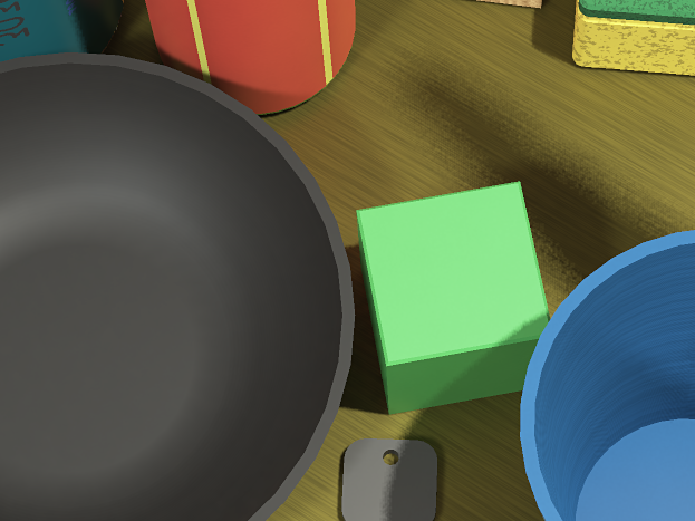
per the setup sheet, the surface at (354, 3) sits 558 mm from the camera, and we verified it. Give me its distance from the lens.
558 mm

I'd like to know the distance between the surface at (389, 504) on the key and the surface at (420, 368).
35 mm

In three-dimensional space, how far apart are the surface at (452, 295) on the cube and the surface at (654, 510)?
67 mm

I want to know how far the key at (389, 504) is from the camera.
526 mm

